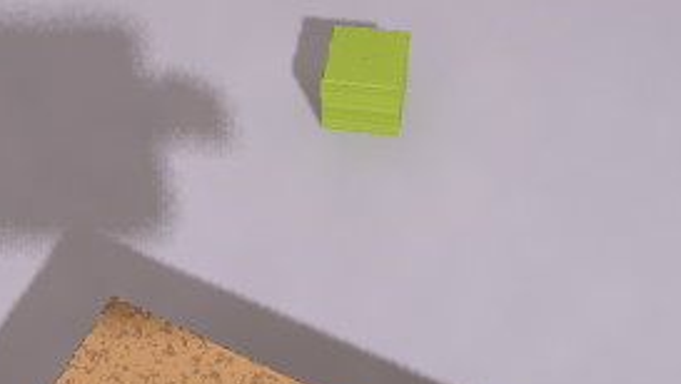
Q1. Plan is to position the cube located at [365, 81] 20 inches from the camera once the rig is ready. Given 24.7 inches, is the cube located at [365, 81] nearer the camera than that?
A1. Yes

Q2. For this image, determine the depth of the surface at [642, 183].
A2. 16.1 inches

